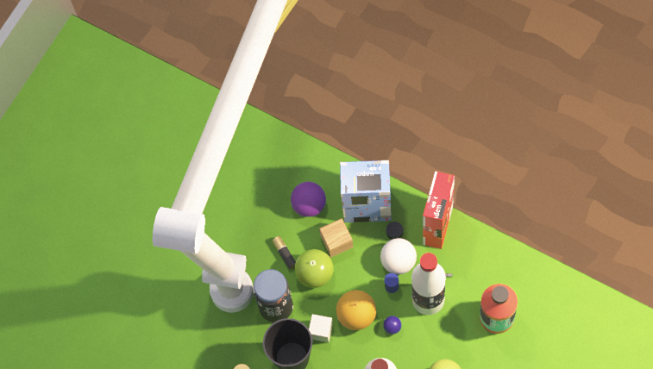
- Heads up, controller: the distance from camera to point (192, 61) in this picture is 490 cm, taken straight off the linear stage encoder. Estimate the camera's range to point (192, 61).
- 490 cm.
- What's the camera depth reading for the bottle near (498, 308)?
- ~361 cm.
